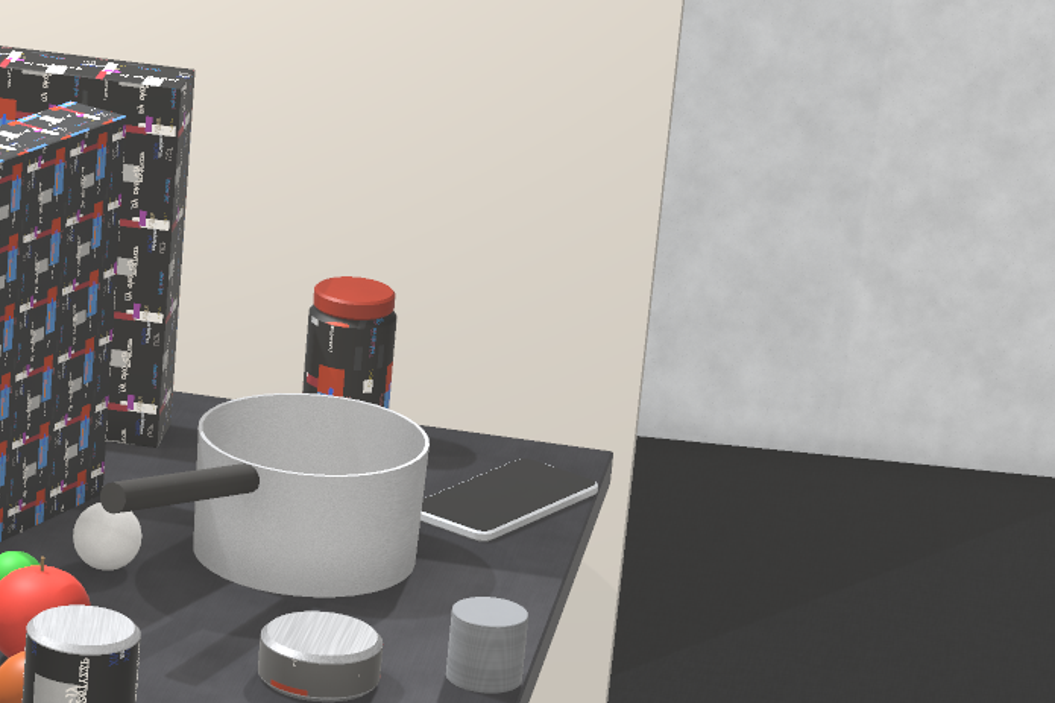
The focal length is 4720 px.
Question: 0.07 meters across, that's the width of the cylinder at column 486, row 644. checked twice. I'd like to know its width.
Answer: 0.07 meters

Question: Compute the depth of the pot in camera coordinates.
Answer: 4.6 meters

